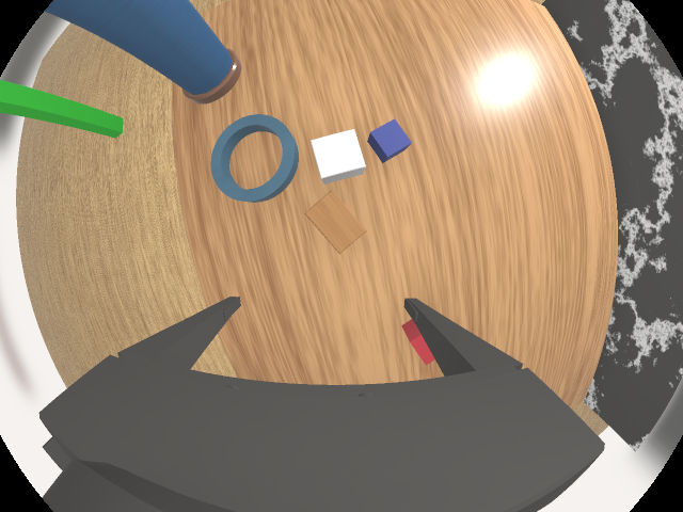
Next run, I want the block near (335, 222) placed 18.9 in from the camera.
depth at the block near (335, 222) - 9.8 in
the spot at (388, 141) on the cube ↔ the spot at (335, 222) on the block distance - 4.1 in
